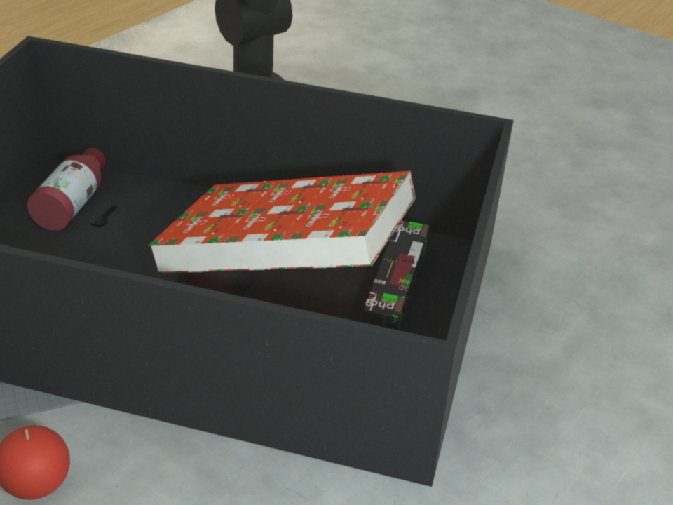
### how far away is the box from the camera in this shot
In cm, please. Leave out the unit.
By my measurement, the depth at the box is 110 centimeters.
110

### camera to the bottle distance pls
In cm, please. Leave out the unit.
119.8

